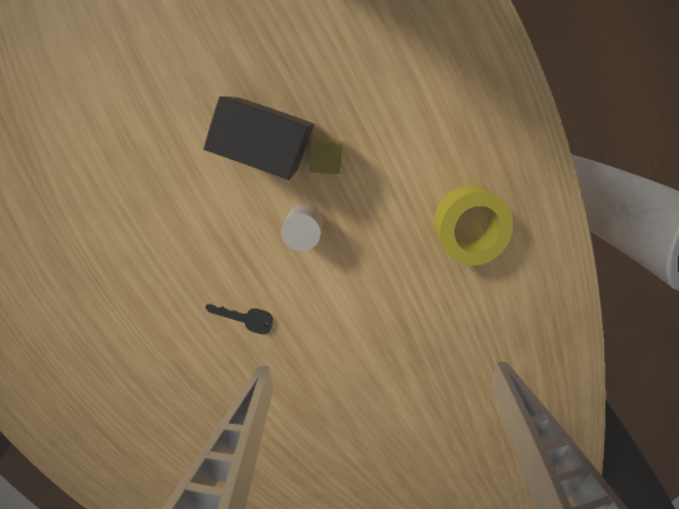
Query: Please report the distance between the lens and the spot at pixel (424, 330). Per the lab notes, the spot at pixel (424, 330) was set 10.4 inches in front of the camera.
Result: 10.4 inches
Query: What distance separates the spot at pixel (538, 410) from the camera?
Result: 3.6 inches
